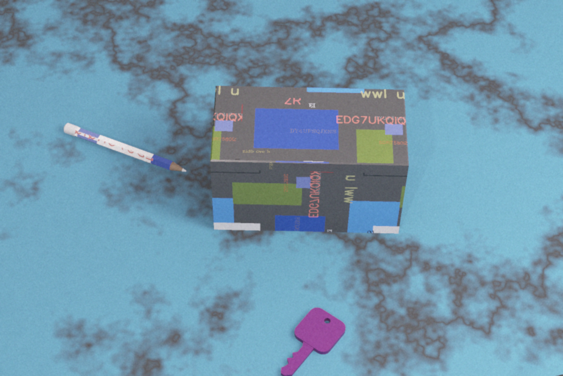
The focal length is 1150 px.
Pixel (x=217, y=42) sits 85cm from the camera.
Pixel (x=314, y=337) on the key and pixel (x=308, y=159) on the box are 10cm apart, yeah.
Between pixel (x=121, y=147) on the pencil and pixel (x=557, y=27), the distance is 32cm.
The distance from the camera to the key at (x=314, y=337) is 65cm.
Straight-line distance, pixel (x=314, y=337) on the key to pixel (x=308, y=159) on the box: 10cm.
